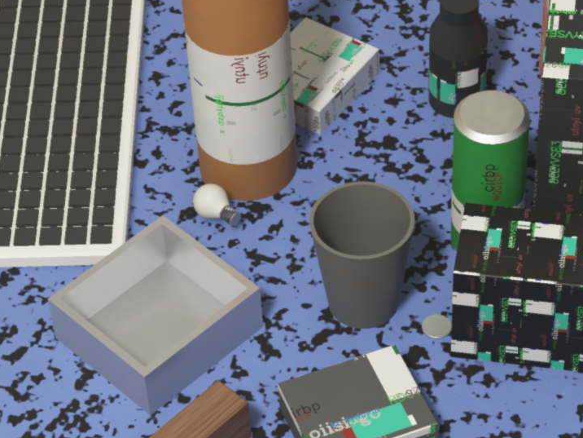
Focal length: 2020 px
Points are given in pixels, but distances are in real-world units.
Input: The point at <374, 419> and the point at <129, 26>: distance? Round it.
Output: About 0.5 m.
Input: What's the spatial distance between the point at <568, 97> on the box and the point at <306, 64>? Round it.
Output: About 0.3 m.
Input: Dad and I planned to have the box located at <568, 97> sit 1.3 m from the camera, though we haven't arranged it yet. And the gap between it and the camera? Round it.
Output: About 1.4 m.
